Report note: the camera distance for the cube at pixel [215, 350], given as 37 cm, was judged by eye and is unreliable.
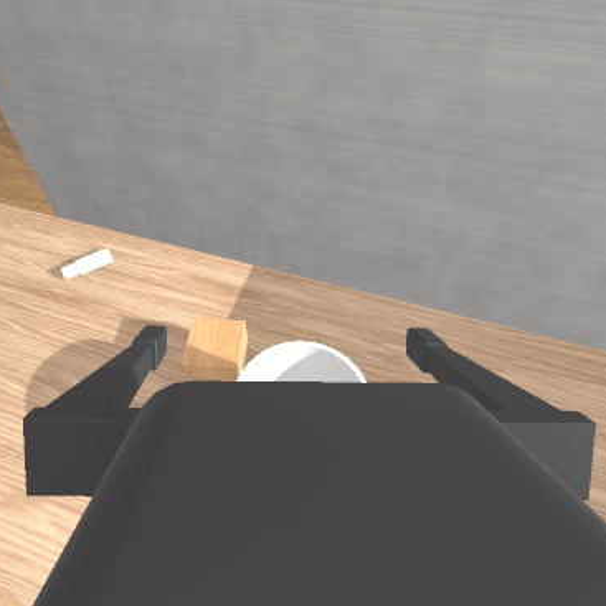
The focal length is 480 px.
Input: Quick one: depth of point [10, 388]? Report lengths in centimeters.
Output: 40.3
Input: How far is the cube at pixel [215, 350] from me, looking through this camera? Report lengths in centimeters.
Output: 37.8
